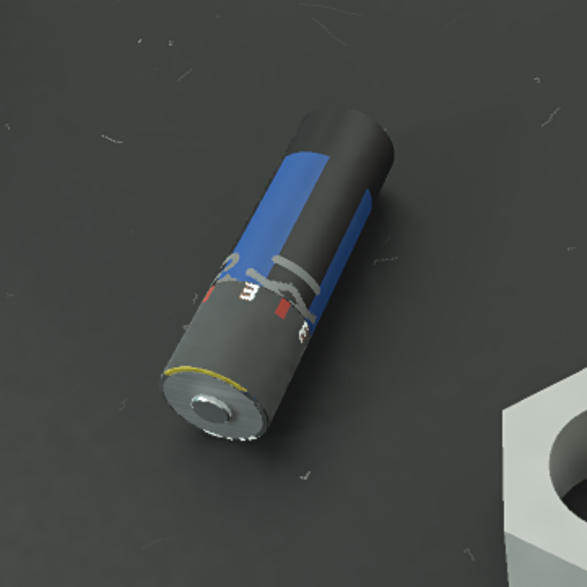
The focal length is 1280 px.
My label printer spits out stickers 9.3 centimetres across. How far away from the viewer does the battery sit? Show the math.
Physical size ≈ 2.0 cm
Endpoints: (232, 246), (330, 295)
Apparent size = sqrt((330 - 232)^2 + (295 - 246)^2) = 110 px
Depth = focal length * physical size / apparent size = 1280 * 2.0 / 110 = 23.3 cm
